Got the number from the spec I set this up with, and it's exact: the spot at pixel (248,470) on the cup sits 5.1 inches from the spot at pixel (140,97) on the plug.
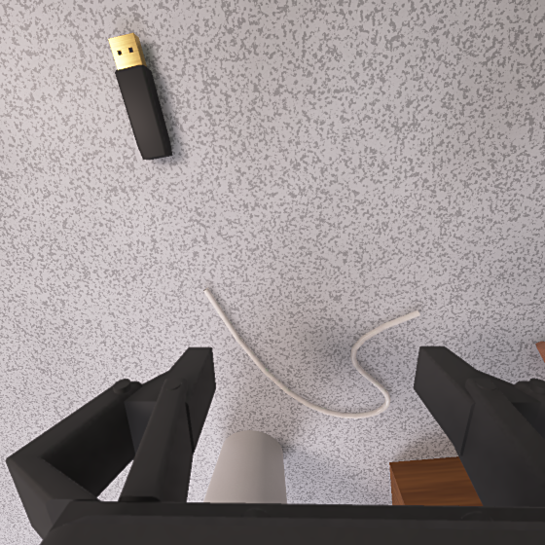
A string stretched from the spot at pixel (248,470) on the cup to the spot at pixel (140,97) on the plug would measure 5.1 inches.
